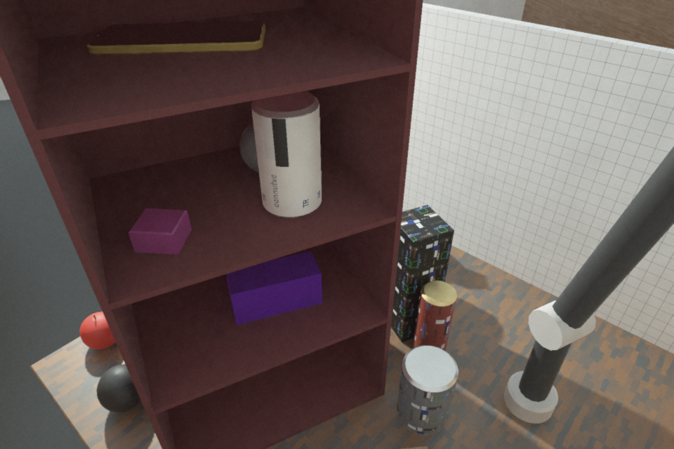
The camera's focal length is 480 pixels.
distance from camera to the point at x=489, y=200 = 89.1cm
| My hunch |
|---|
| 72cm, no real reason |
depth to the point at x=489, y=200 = 89.1cm
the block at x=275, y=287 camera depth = 59.5cm
